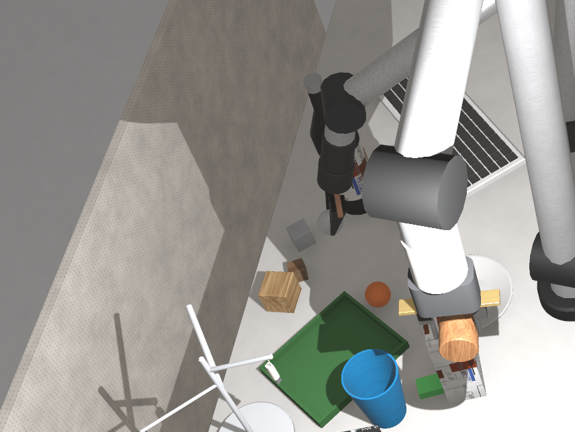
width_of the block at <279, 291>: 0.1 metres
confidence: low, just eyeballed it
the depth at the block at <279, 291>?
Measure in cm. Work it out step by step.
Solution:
Physical size ≈ 7.0 cm
Edge pixels: (259, 290), (300, 293)
Size in the image = √((300 - 259)² + (293 - 290)²) = 41 px
Focal length ≈ 1200 px
Distance = focal length · physical size / size in the image = 1200 · 7.0 / 41 = 204.9 cm
